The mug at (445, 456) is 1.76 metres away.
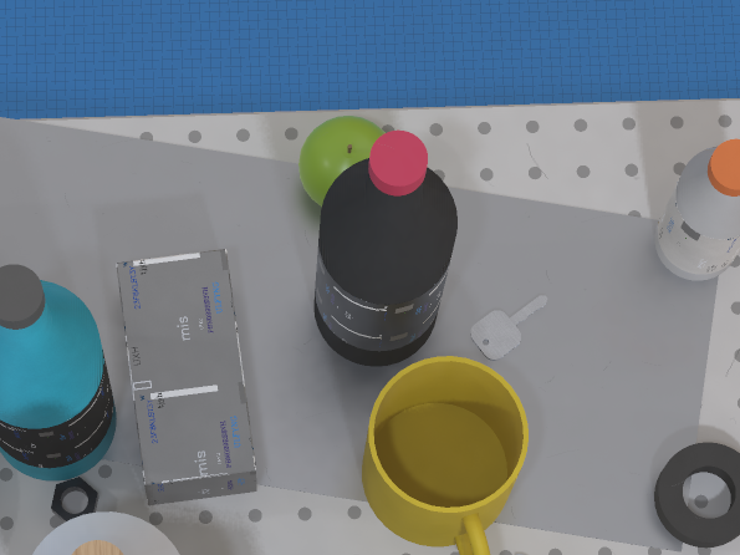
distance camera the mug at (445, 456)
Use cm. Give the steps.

Distance ≈ 176.0 cm (from the question)
So the depth is 176.0 cm.
